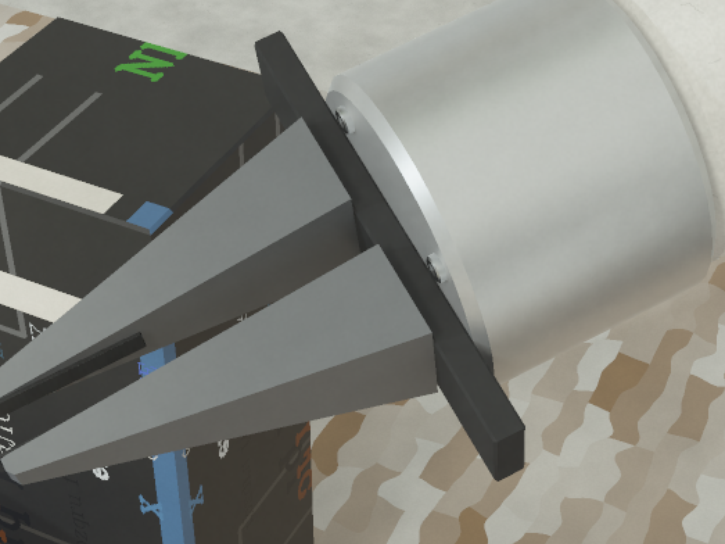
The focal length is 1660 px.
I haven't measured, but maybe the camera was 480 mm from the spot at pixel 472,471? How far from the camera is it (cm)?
54.7 cm
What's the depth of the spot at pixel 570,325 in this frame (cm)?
28.7 cm
